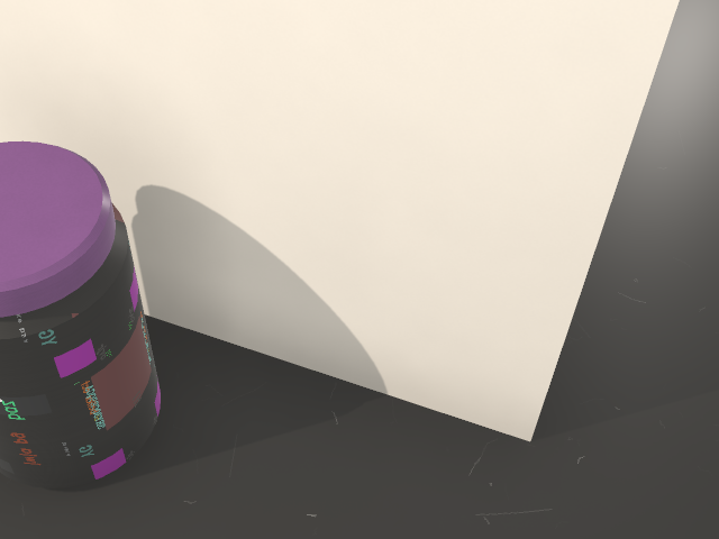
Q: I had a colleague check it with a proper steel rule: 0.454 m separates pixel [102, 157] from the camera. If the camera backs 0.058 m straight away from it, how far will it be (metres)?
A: 0.512 m
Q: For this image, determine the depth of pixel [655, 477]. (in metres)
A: 0.486 m
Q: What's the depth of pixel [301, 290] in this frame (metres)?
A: 0.473 m
